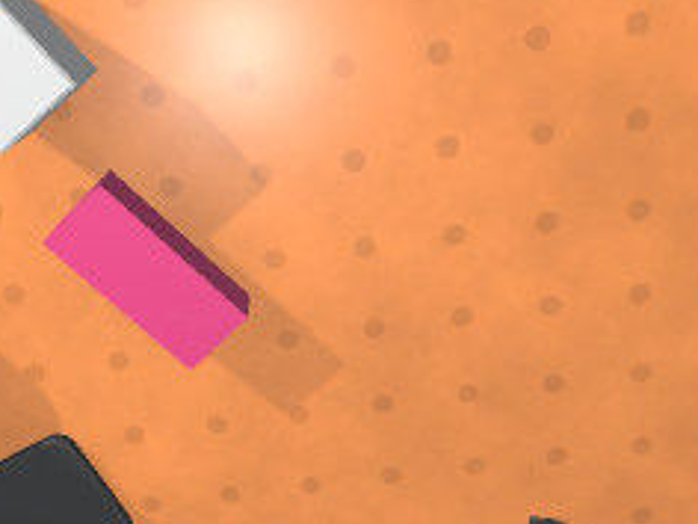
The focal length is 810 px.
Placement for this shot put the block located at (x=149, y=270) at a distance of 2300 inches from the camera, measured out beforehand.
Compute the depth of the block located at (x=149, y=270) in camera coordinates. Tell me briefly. Roughly 13.9 inches. The 2300 inches figure must have the wrong number or unit.
